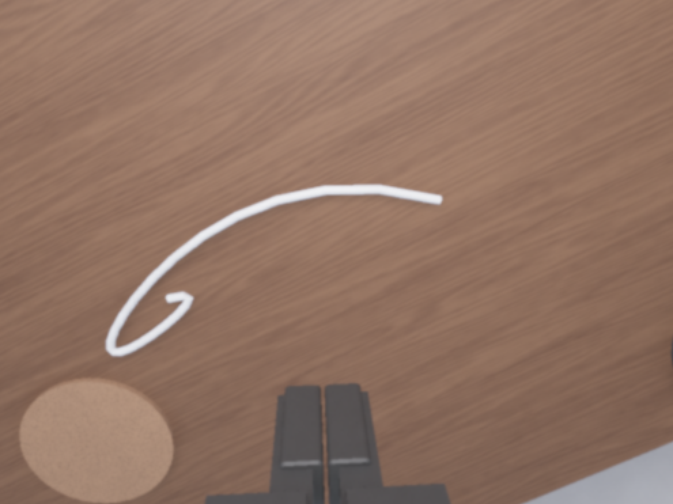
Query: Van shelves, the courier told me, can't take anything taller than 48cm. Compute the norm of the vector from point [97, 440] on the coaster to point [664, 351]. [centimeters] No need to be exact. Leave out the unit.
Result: 37
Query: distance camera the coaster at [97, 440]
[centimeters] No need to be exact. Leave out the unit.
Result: 35
